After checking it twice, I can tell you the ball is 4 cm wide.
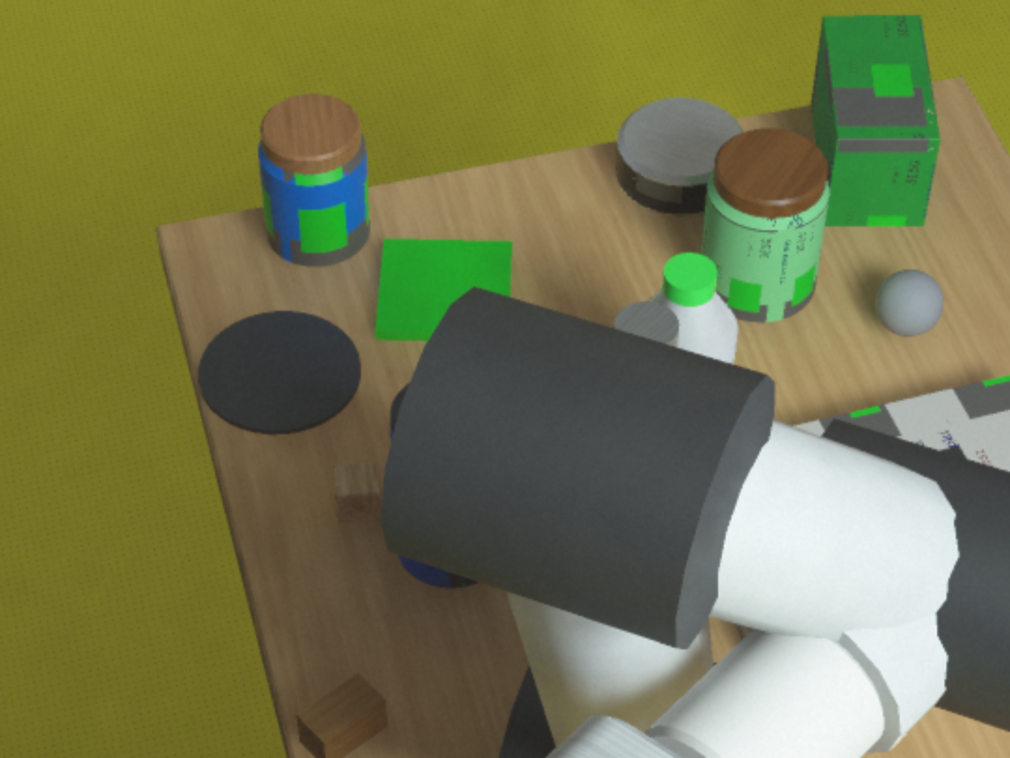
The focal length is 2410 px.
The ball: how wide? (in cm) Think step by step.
Physical size = 4.0 cm (from the question)
No estimate is needed, so the answer is 4.0 cm.
